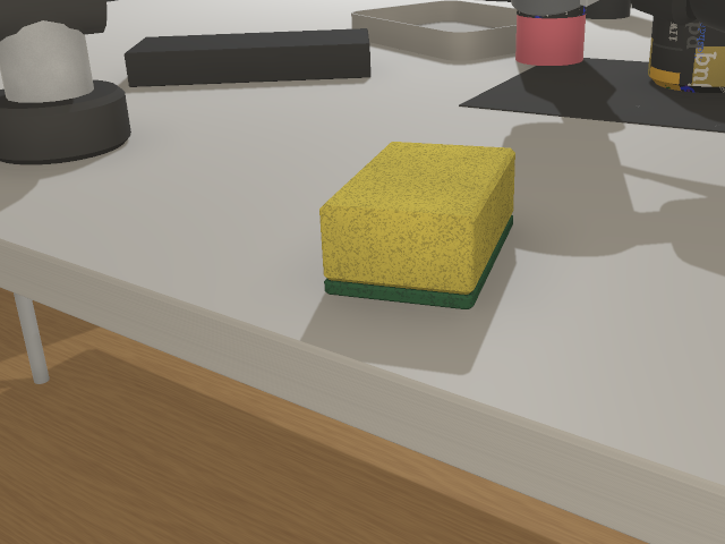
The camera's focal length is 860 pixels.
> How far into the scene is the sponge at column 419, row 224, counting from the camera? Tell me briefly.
Looks like 0.322m.
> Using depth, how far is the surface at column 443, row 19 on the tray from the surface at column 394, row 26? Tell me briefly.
About 0.162m.
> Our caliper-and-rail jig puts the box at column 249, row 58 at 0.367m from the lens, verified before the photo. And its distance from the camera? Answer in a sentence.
The depth is 0.367m.
